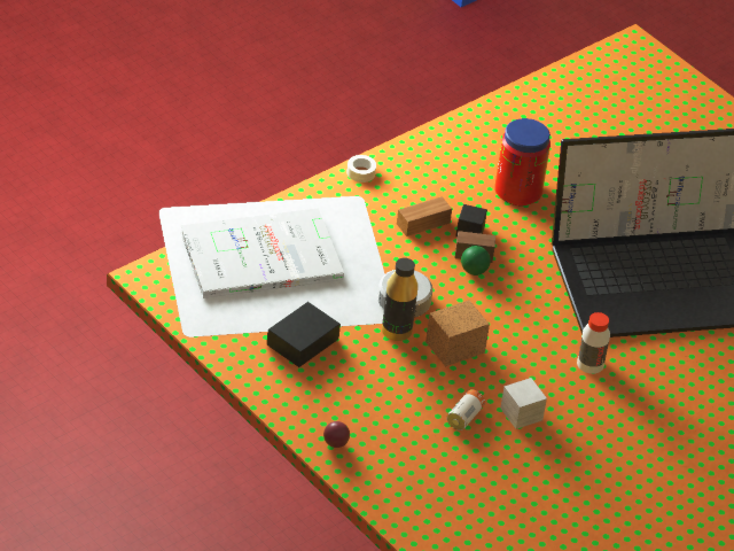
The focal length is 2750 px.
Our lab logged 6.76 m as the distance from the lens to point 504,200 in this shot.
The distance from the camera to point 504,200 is 6.76 m.
